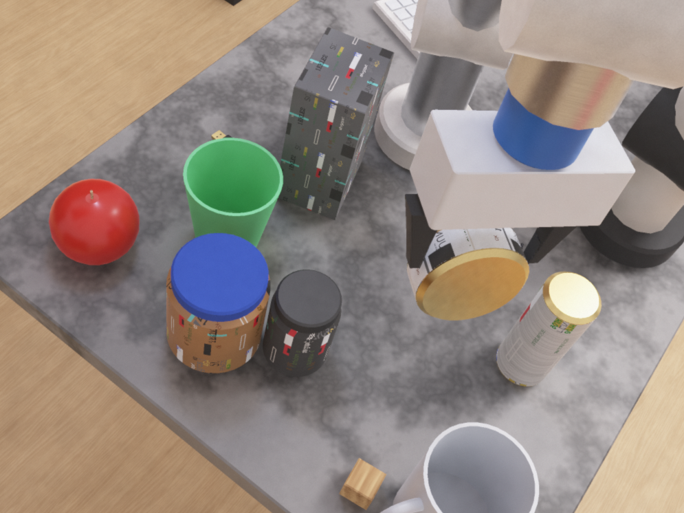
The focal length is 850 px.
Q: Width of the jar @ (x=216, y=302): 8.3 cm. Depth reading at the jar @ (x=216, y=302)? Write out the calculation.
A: Actual size ~ 8.3 cm (from the question)
Edges: (166, 303), (267, 303)
Size in the image = 267 - 166 = 101 px
Depth = focal length * actual size / size in the image = 850 * 8.3 / 101 = 69.9 cm
